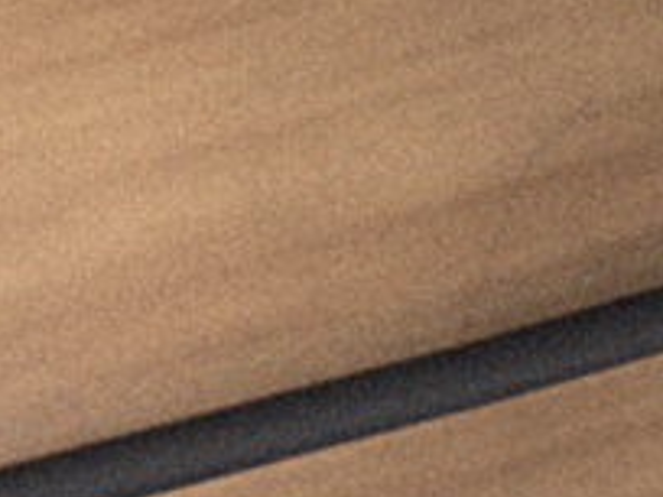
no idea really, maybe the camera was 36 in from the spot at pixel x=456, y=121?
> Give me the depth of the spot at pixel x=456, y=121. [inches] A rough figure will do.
6
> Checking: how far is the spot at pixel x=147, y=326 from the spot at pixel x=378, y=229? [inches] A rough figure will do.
1
